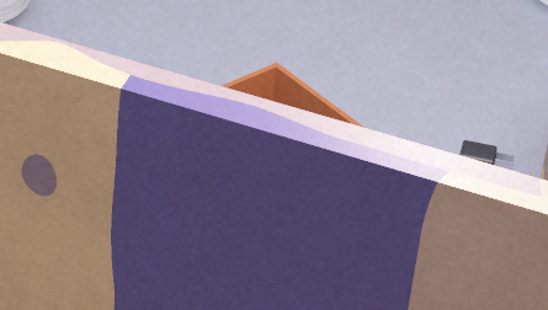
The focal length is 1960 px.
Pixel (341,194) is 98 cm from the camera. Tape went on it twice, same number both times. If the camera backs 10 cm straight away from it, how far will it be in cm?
108 cm
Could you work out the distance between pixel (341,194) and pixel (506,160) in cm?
approximately 123.1 cm
